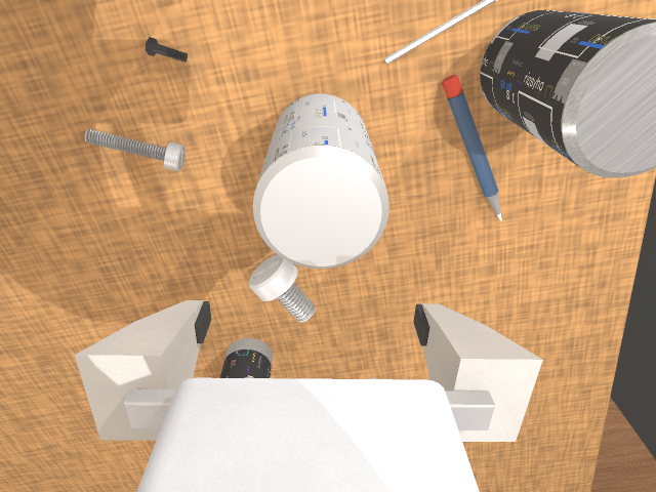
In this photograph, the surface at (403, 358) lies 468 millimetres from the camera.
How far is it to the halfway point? 234 millimetres
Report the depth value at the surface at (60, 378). 474 millimetres
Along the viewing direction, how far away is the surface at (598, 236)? 396 millimetres
